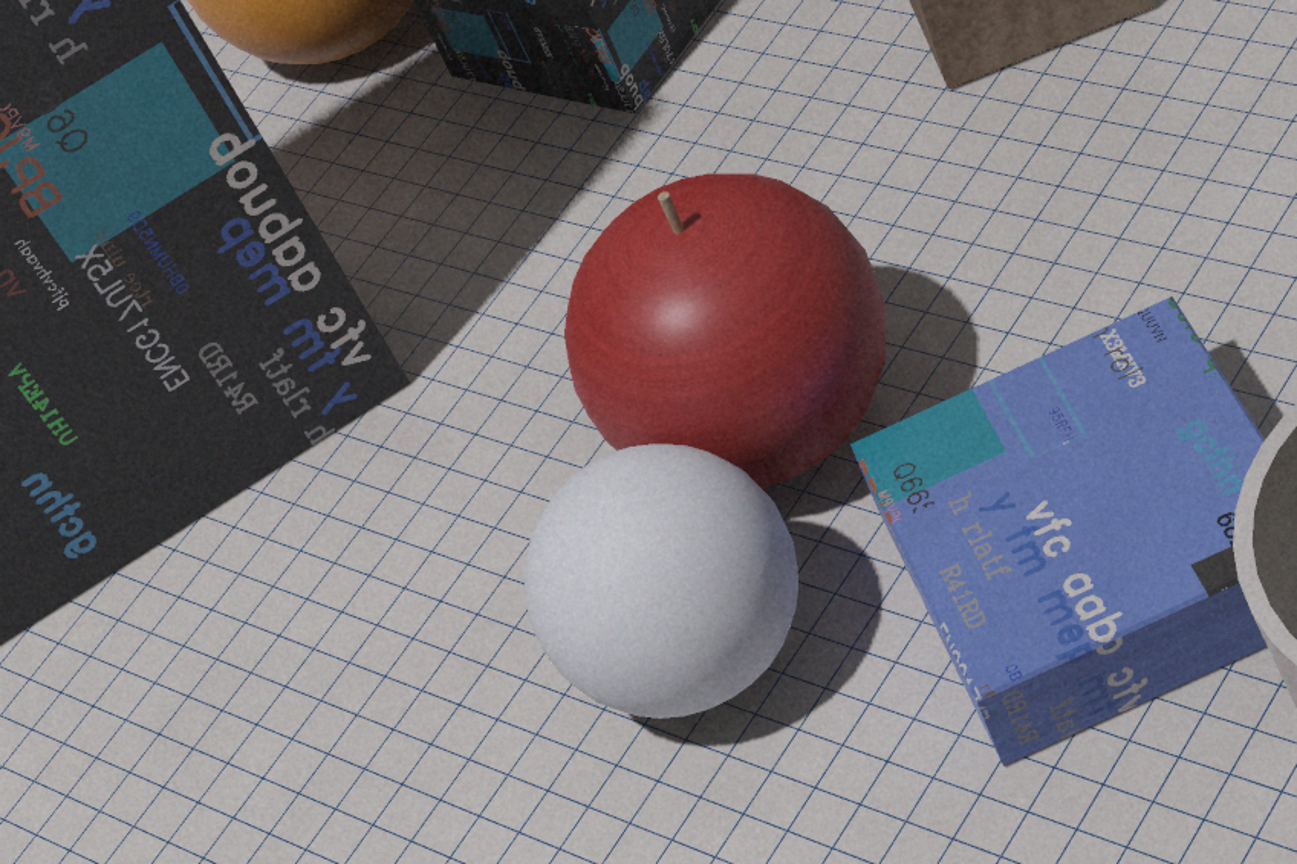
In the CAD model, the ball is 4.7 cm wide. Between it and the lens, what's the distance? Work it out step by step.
Real span = 4.7 cm, as given
Endpoints: (564, 484), (756, 677)
Span in pixels = sqrt((756 - 564)**2 + (677 - 484)**2) = 272 px
Focal length ~ 2690 px
Distance from the camera = focal length * real span / span in pixels = 2690 * 4.7 / 272 = 46.5 cm
